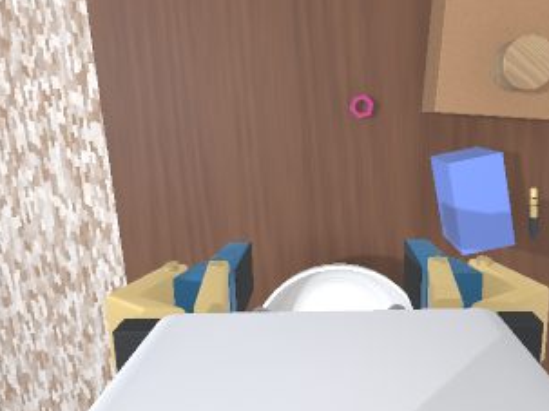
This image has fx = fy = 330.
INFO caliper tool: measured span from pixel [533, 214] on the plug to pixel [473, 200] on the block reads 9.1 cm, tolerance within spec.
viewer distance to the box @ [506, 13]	21.5 cm
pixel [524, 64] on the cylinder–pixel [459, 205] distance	12.1 cm
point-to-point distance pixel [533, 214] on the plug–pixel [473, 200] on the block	9.1 cm
